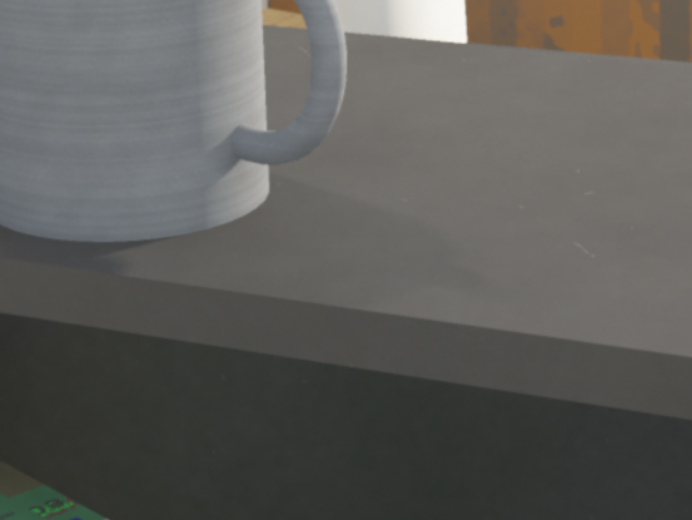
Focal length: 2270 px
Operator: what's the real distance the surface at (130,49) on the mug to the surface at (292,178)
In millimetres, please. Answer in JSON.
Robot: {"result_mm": 89}
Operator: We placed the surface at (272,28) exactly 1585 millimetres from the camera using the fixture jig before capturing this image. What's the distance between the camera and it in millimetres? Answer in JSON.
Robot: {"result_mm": 1585}
